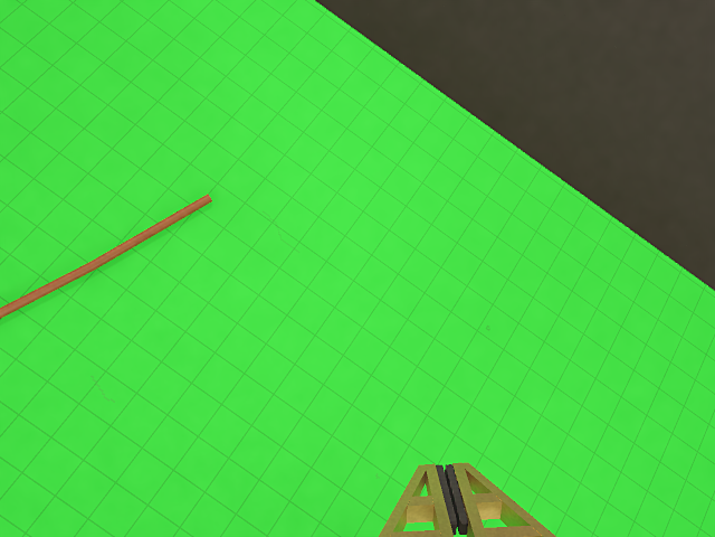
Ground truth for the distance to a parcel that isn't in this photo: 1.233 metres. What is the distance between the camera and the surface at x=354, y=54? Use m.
The range from the camera to the surface at x=354, y=54 is 0.211 m.
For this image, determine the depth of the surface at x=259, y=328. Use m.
The distance between the lens and the surface at x=259, y=328 is 0.179 m.
